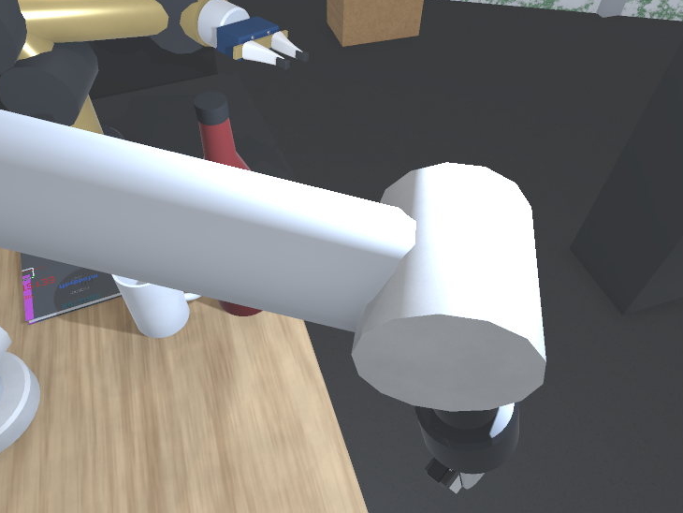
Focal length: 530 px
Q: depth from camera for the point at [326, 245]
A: approx. 10.3 in
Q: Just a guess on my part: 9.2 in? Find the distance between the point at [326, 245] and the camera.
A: approx. 10.3 in
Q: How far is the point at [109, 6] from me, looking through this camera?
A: approx. 29 in
